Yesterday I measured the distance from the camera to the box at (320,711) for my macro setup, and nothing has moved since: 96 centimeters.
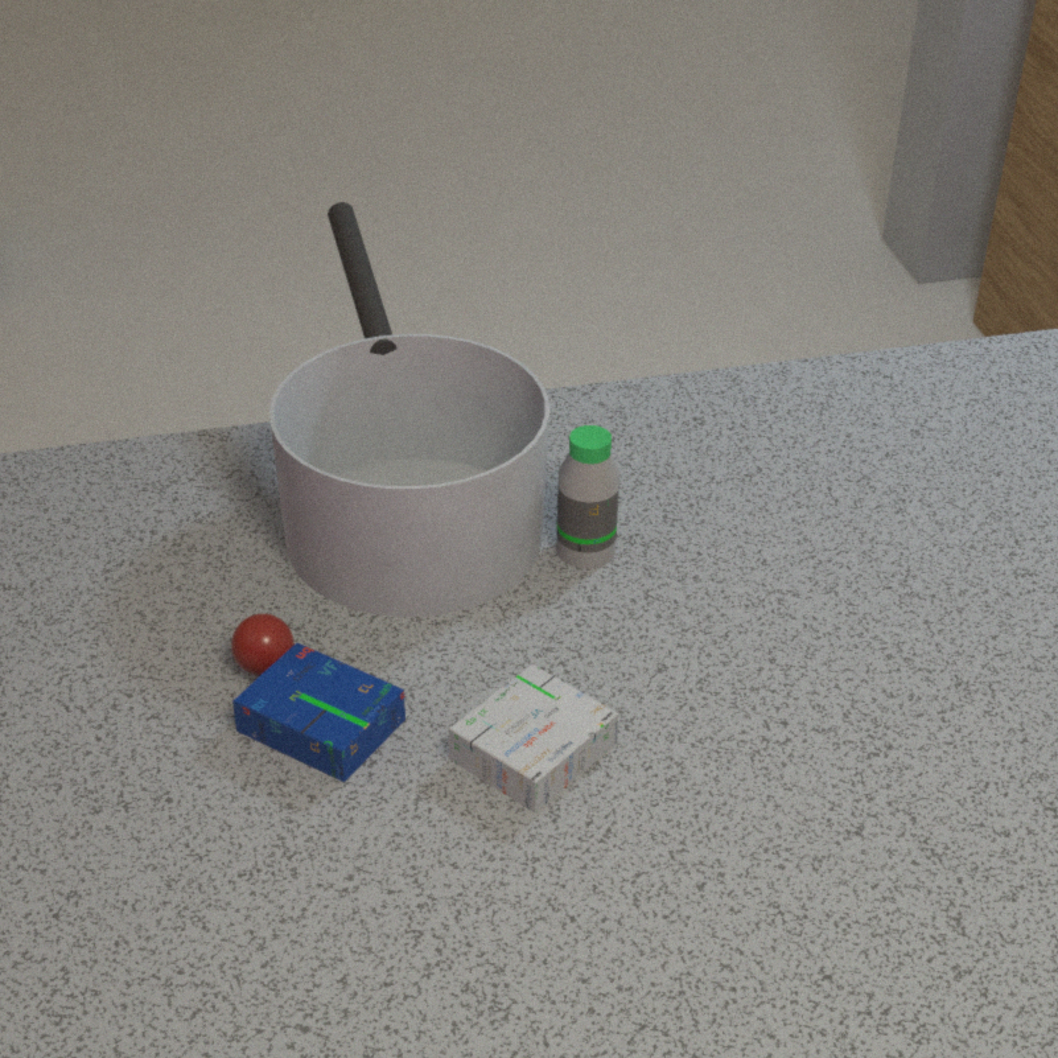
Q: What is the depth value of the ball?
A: 99.4 centimeters
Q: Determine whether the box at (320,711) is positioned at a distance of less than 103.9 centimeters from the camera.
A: yep
